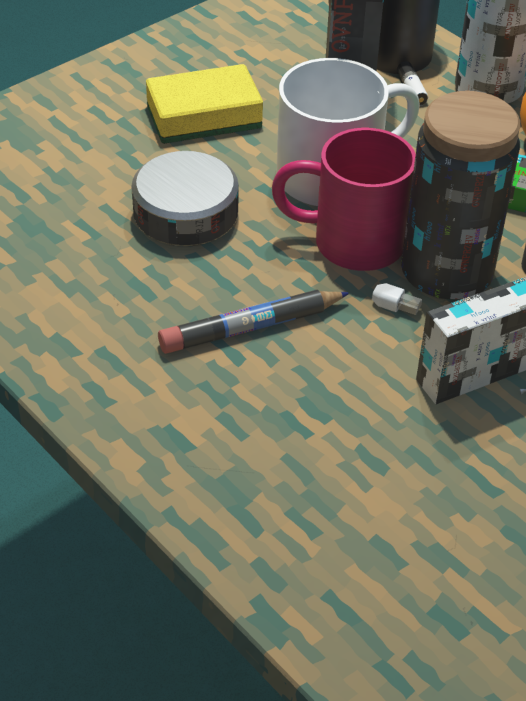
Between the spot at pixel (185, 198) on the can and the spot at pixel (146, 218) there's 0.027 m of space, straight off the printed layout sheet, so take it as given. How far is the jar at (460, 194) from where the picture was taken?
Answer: 0.726 m
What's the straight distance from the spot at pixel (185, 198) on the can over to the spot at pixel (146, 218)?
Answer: 0.027 m
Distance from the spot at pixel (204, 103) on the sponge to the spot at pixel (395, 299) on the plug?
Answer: 0.211 m
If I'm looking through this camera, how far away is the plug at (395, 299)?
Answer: 0.774 m
